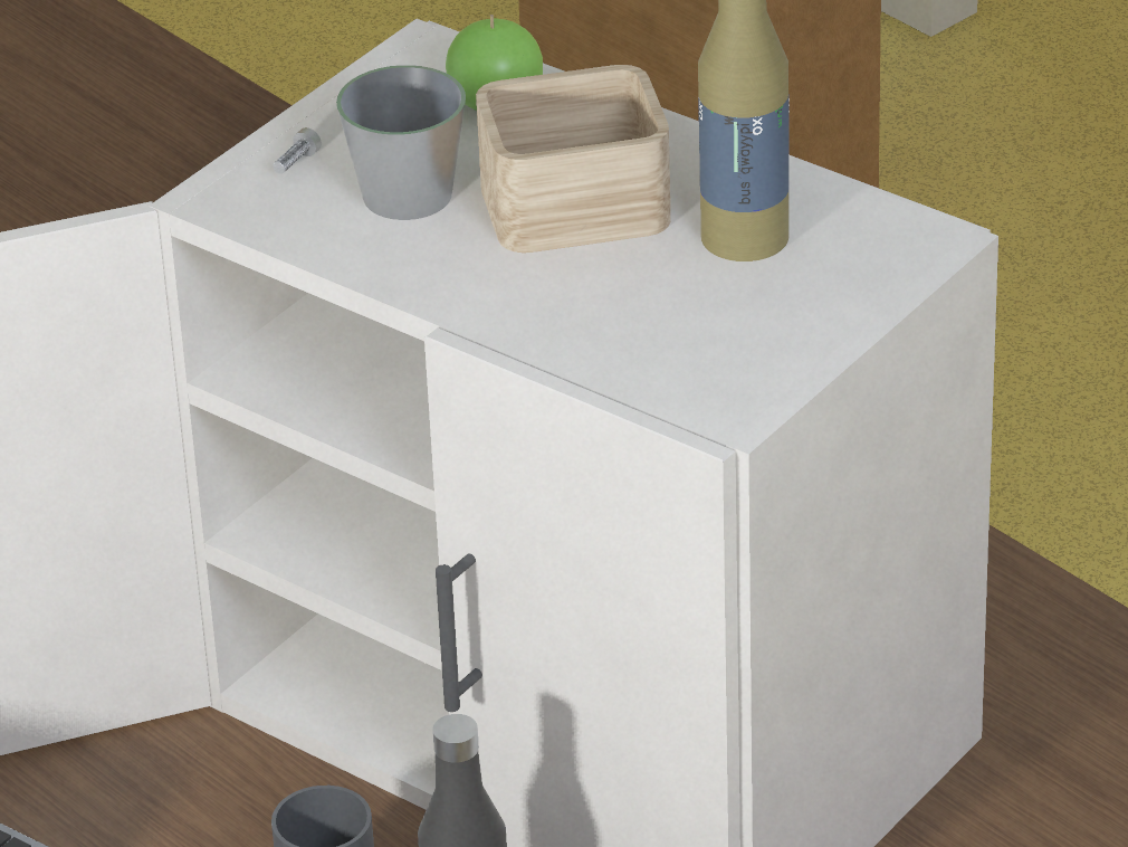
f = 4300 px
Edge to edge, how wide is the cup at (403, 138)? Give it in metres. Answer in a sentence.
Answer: I'd put it at 0.08 m.
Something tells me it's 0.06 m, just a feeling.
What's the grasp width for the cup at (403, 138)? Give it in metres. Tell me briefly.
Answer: Just about 0.08 m.
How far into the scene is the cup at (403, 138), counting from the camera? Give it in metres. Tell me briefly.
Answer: Roughly 2.9 m from the viewpoint.
